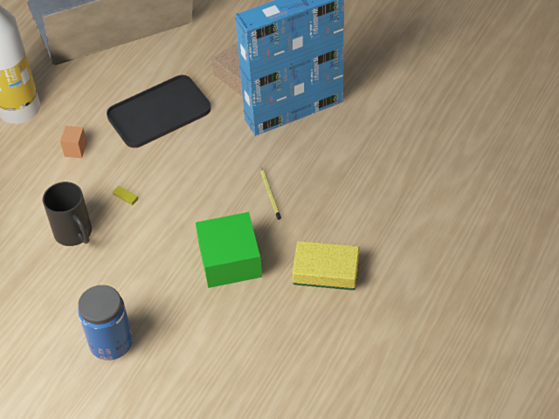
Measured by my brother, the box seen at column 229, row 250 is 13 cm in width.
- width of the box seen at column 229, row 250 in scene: 13 cm.
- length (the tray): 25 cm.
